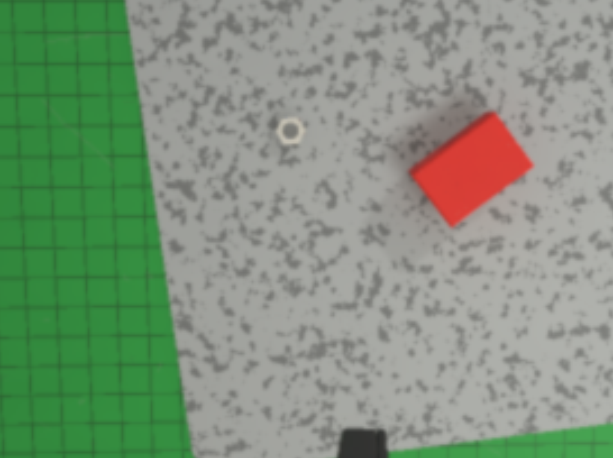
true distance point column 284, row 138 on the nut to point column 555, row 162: 142 millimeters
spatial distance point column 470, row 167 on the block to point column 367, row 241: 70 millimeters
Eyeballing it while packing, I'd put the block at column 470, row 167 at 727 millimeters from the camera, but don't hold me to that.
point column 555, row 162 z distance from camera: 384 millimeters
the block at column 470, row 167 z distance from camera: 362 millimeters
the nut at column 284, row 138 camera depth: 385 millimeters
